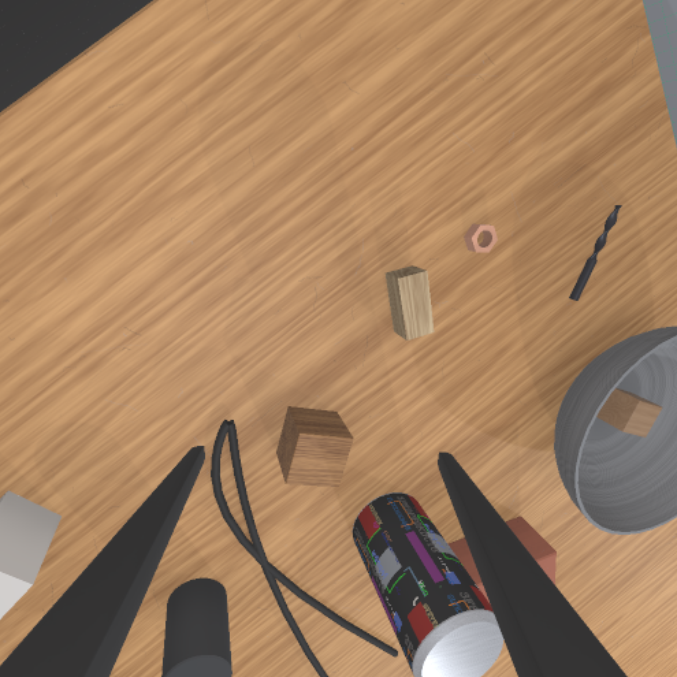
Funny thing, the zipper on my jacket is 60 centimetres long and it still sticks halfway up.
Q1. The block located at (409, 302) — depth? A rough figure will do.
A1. 29 centimetres.

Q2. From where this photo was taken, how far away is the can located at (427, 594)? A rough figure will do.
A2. 28 centimetres.

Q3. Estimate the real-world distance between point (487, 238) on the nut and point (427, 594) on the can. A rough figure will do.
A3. 25 centimetres.

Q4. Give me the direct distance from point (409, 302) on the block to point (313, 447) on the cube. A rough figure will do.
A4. 12 centimetres.

